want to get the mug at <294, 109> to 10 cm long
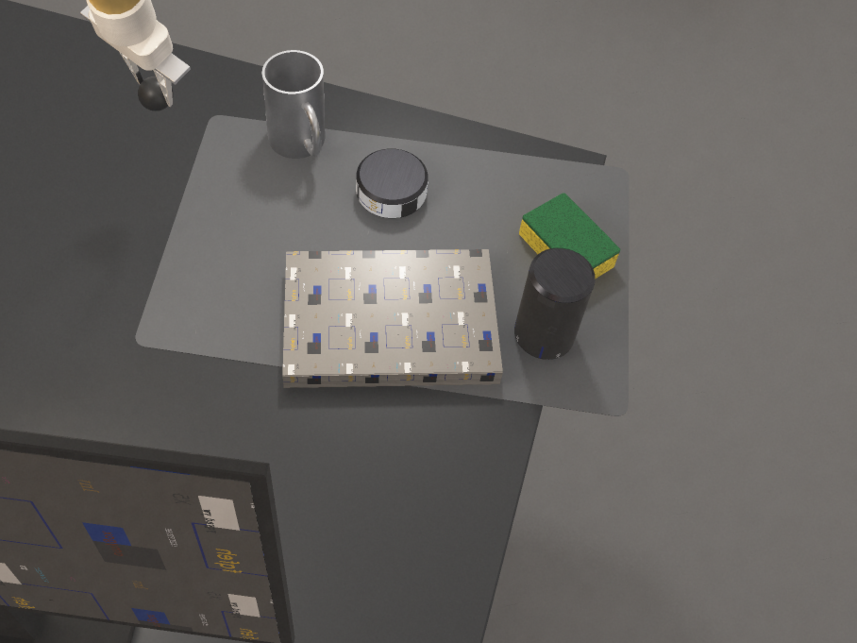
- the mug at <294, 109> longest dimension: 13.1 cm
